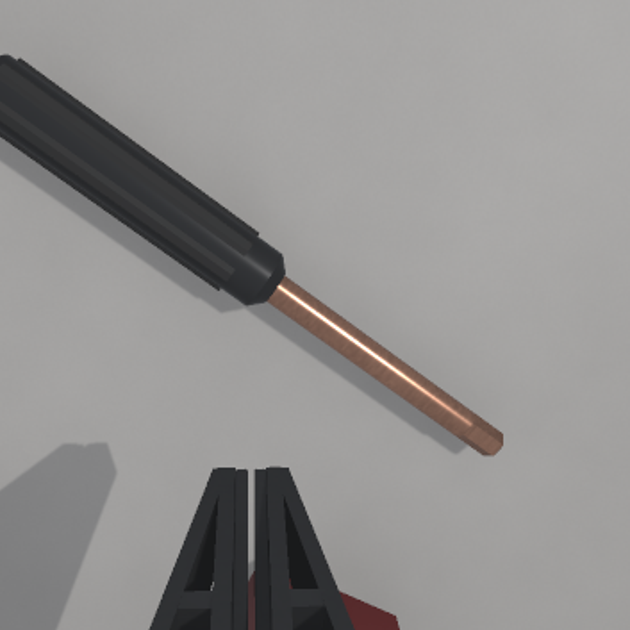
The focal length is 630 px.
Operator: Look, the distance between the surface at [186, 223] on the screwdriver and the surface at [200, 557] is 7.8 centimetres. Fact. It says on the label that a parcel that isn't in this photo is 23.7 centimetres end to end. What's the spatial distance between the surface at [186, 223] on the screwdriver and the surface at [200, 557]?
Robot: 7.8 centimetres
